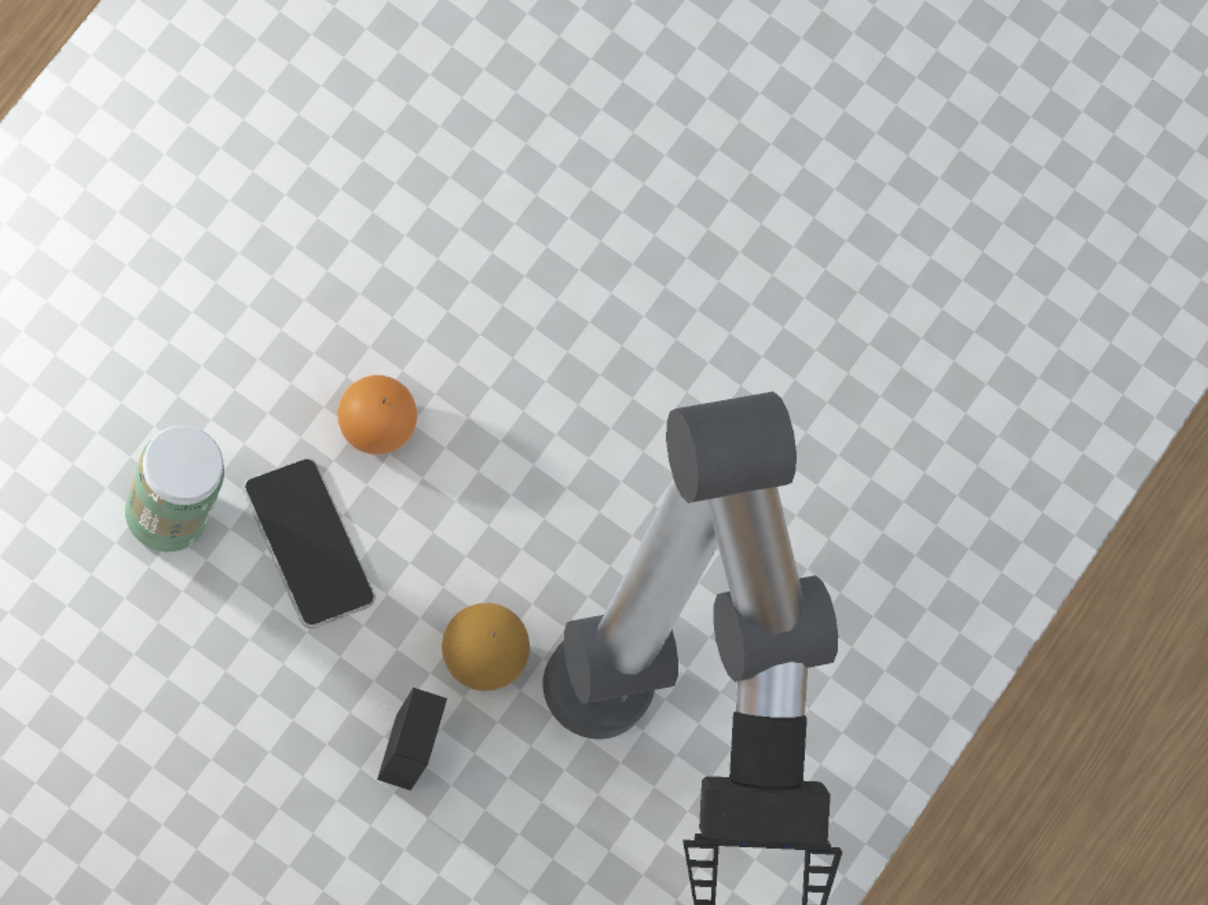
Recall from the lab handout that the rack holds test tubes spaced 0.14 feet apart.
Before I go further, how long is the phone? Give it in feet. About 0.5 feet.
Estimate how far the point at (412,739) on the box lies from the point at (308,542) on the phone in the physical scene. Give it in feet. Around 0.8 feet.
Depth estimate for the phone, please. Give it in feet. Depth: 12.4 feet.
